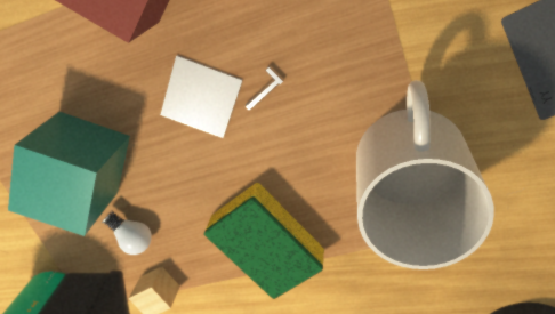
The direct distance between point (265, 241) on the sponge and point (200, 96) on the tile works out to 5.1 in.
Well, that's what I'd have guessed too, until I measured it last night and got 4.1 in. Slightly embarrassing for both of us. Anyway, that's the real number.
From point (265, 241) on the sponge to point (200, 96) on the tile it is 4.1 in.
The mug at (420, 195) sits 12.7 in from the camera.
